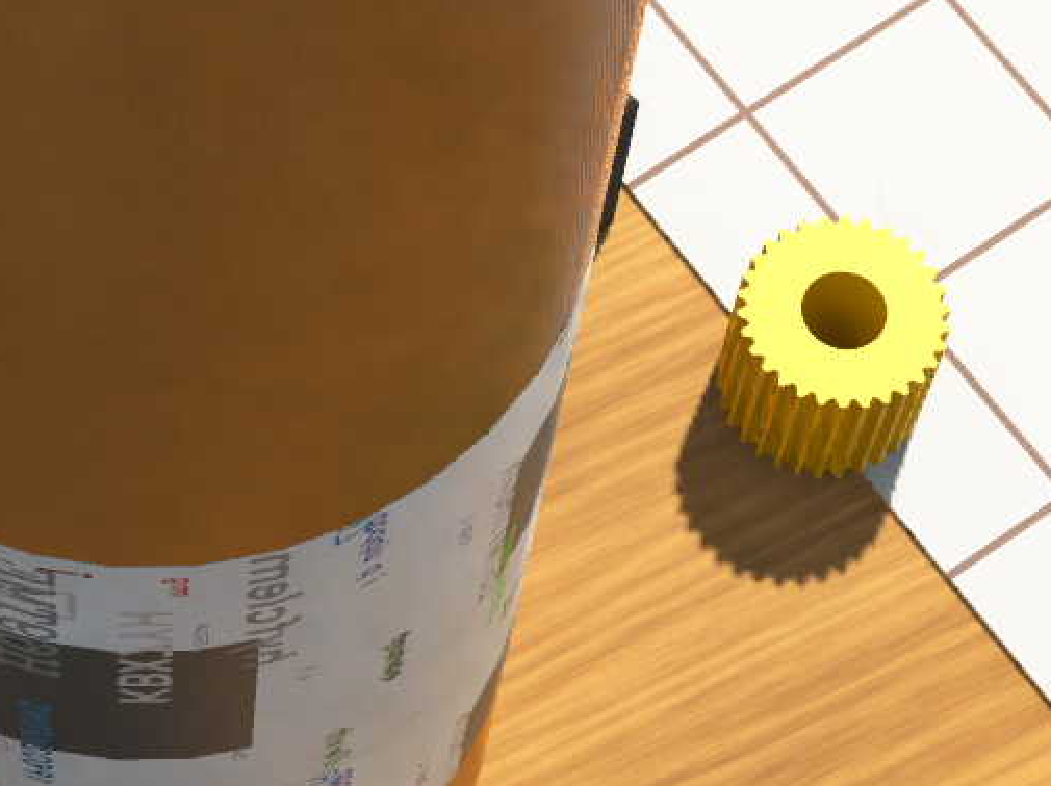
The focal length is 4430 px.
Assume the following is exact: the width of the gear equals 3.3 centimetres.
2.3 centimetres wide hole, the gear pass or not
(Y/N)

N

